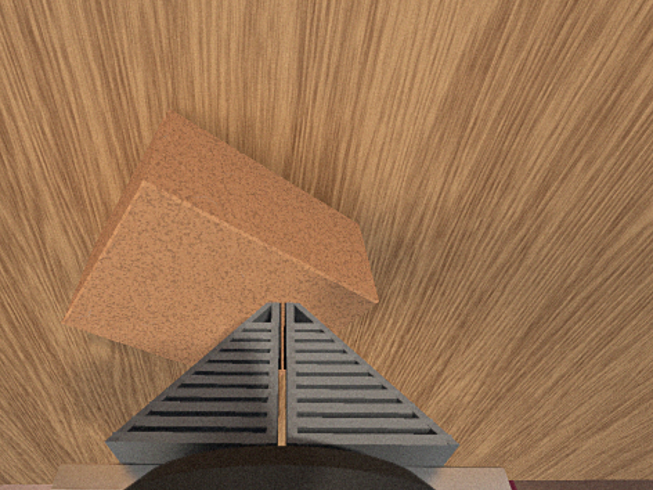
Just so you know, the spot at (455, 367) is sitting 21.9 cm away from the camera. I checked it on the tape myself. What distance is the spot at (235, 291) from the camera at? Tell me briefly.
11.1 cm.

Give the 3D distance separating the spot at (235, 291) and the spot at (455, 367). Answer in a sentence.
It comes to 14.9 cm.

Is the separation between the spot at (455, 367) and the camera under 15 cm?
nope

